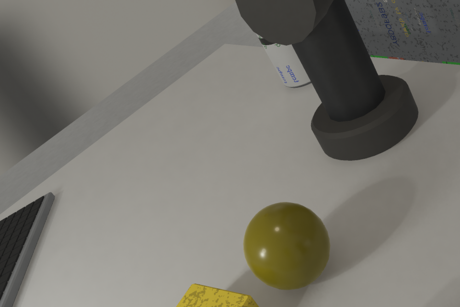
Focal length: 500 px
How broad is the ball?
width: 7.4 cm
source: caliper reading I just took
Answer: 7.4 cm.
